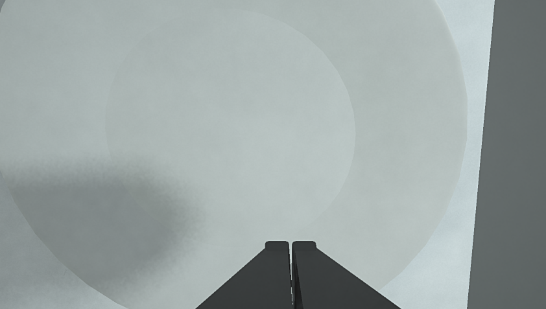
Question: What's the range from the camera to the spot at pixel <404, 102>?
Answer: 0.211 m.

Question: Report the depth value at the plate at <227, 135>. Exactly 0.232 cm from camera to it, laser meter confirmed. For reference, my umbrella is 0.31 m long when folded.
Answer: About 0.232 m, going by the photo. Is 0.232 cm a typo?

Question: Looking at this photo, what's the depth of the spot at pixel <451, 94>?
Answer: 0.199 m.

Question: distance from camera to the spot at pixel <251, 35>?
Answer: 0.211 m.

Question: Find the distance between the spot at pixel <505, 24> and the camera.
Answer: 0.791 m.

